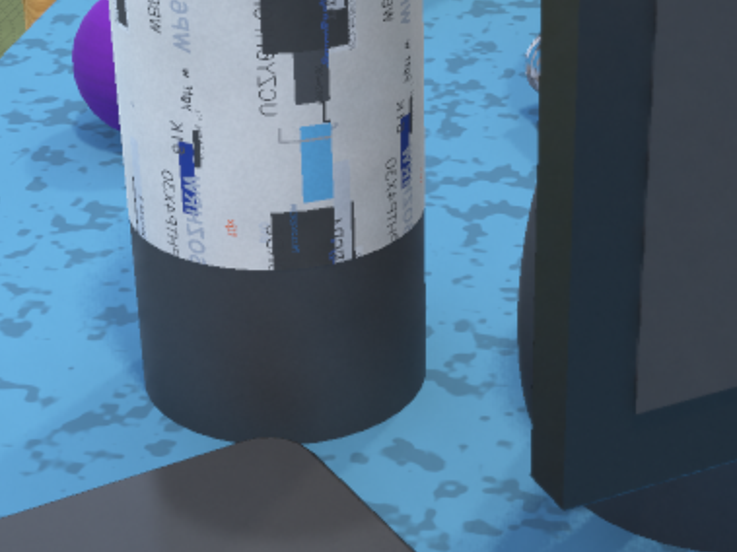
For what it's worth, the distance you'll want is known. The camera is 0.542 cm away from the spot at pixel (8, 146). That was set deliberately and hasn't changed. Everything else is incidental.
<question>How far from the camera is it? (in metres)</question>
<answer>It looks closer to 0.542 m, so I'd double-check that 0.542 cm.</answer>
